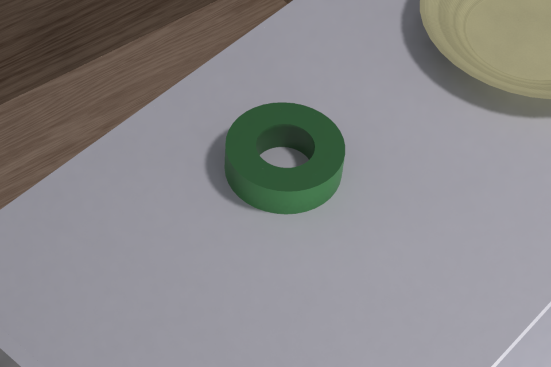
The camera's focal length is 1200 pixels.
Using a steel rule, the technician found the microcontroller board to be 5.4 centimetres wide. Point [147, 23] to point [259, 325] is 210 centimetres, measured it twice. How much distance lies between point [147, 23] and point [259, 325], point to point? 210 centimetres
